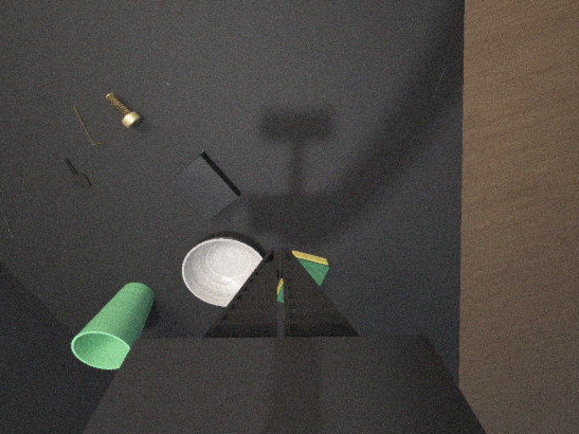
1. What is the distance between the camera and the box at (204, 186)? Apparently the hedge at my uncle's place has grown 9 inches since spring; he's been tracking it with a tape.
about 14 inches
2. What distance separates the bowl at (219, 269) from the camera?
about 17 inches
